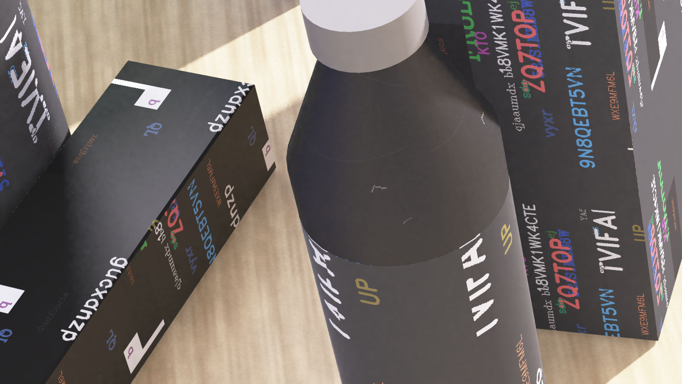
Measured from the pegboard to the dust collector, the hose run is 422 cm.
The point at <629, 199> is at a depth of 71 cm.
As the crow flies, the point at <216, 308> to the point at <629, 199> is 15 cm.
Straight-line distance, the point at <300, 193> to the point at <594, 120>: 9 cm.
